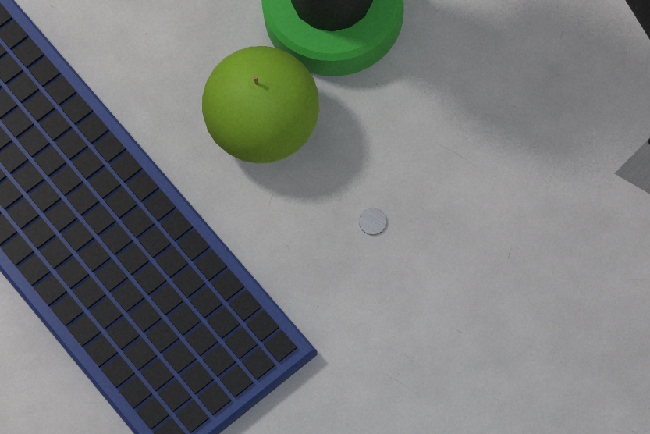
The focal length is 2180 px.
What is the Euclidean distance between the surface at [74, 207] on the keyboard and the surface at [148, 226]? 0.05 meters.
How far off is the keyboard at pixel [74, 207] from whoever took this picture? 1.52 meters.
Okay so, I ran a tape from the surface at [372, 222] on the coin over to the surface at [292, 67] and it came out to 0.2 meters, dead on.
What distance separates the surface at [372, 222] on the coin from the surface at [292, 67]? 0.2 meters.
